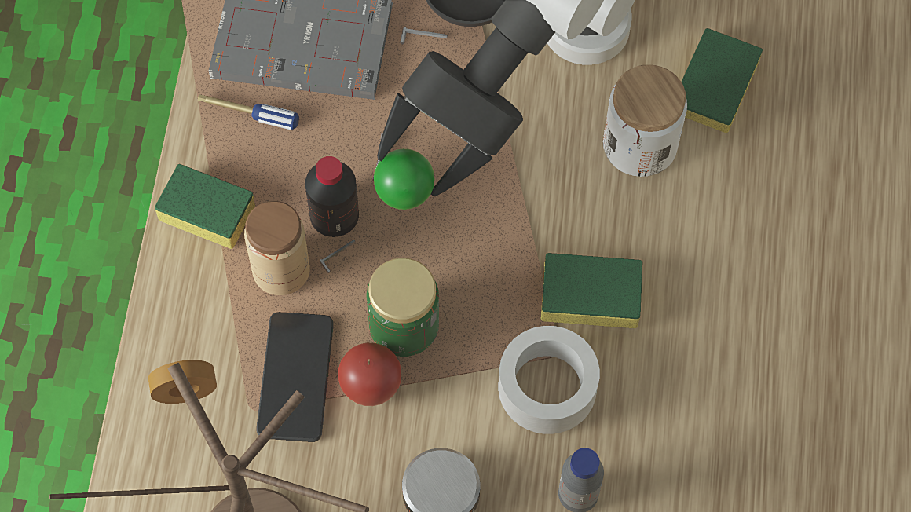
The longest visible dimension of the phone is 0.15 m.
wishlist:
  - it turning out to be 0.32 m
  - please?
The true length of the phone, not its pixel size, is 0.15 m.
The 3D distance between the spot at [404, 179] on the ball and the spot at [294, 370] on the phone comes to 0.27 m.
